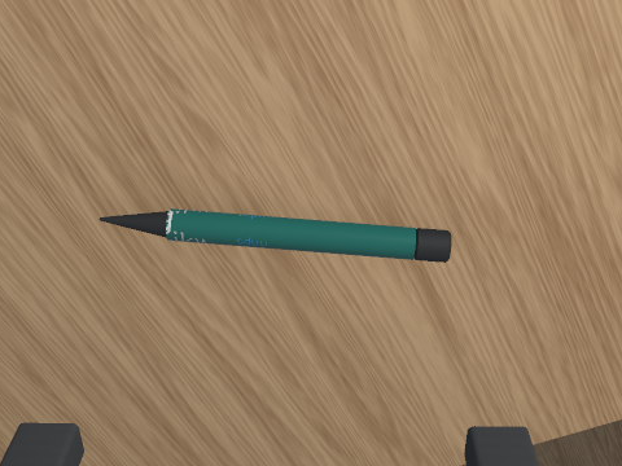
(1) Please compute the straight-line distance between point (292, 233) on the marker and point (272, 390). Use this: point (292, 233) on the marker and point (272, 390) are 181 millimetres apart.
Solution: 181 millimetres
